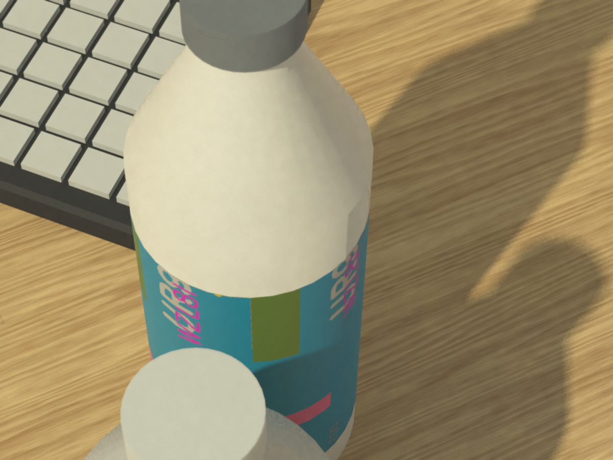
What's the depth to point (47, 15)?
About 0.617 m
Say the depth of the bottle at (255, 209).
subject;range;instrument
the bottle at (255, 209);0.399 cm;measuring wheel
I think there's been a mix-up: it looks like 0.399 m, not 0.399 cm.
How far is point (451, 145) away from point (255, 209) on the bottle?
About 0.219 m
